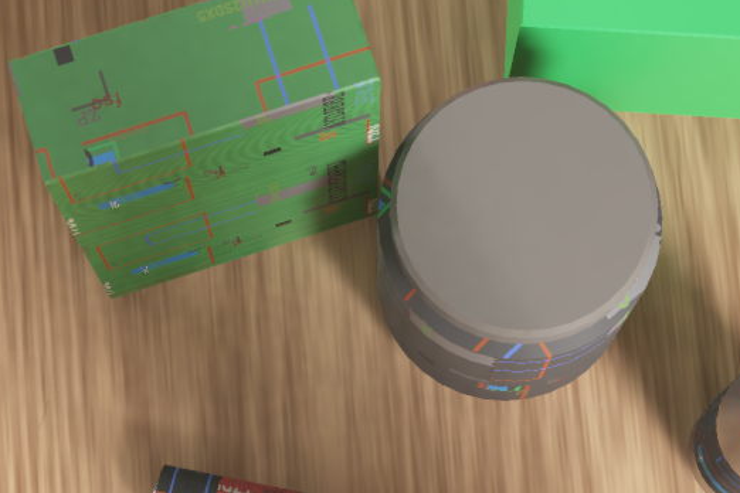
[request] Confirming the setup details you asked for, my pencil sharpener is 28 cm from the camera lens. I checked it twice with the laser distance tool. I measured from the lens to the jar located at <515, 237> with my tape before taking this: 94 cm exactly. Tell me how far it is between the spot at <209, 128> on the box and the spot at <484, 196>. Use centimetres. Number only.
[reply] 13
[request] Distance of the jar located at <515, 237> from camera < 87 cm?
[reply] no
